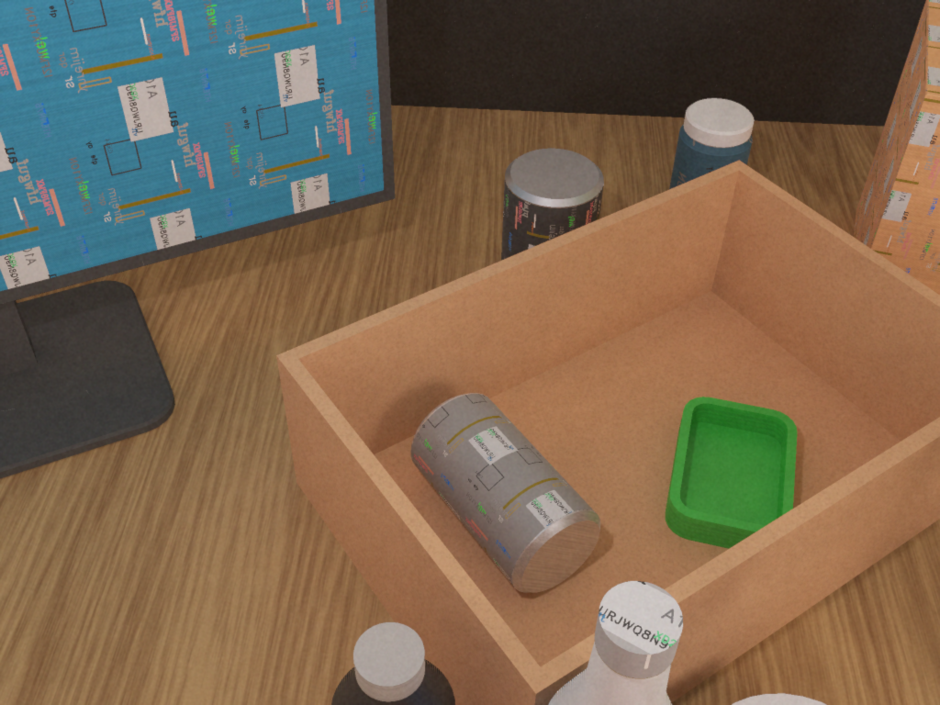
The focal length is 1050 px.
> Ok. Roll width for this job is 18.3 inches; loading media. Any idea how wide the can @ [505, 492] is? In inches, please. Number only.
2.5
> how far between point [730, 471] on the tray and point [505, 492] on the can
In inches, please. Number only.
7.1
